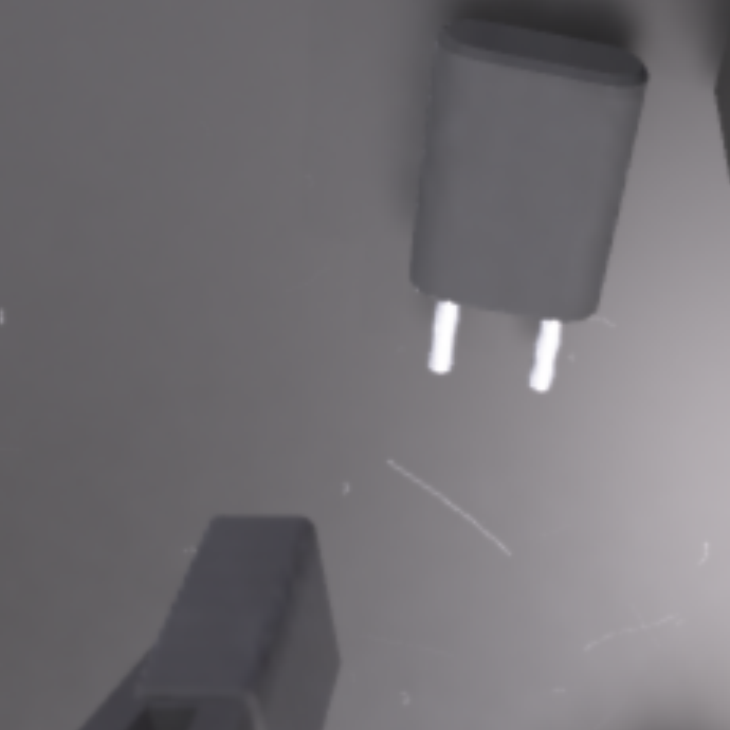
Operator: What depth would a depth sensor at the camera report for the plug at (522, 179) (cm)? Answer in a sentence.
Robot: It's about 19.4 centimeters away.
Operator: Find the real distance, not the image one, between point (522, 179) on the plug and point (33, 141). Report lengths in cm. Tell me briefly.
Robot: 8.9 centimeters
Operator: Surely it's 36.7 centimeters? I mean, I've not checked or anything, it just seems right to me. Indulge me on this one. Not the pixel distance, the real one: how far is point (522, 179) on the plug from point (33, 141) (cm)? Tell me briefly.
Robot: Roughly 8.9 centimeters in a straight line.
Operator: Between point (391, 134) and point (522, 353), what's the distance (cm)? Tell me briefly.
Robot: 4.9 centimeters
